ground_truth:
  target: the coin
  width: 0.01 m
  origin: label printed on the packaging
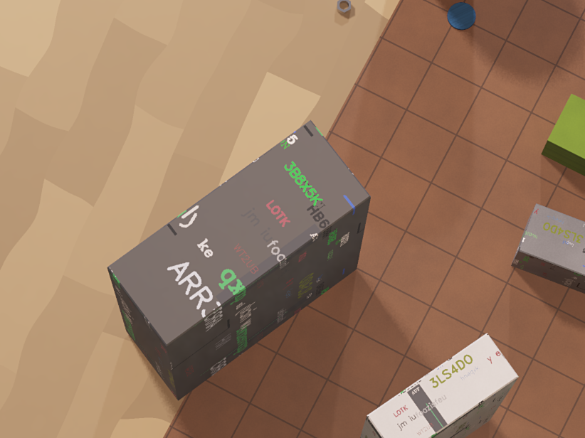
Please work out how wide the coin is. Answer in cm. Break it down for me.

True span: about 1.0 cm (from the question)
Answer: 1.0 cm
